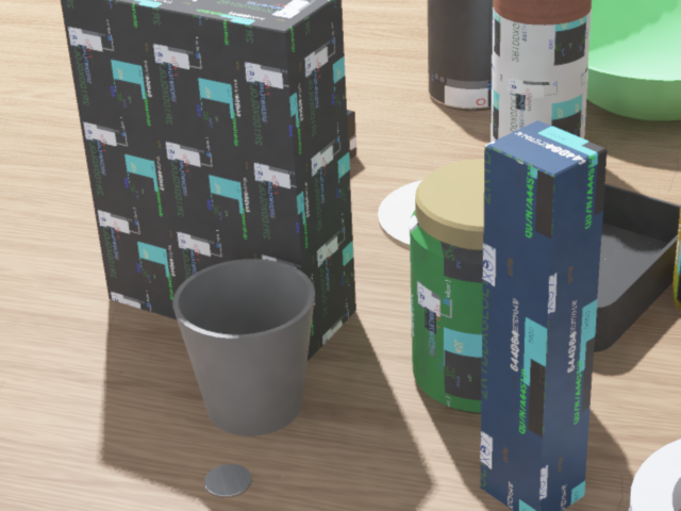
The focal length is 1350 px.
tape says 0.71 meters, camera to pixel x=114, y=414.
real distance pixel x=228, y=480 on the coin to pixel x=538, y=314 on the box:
0.187 meters
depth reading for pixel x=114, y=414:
0.71 meters
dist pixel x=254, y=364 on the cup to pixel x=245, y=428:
0.046 meters
